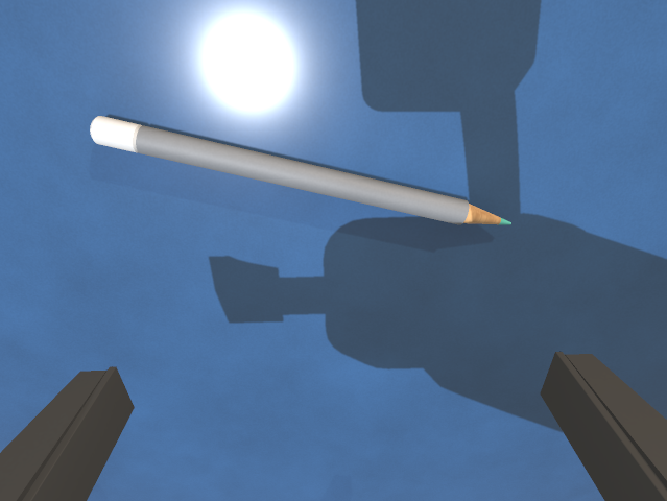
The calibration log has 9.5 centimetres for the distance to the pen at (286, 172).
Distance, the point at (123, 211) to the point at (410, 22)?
~9.2 centimetres
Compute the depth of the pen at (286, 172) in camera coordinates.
9.5 centimetres
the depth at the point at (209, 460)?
~16 centimetres
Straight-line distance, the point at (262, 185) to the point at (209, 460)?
~12.8 centimetres
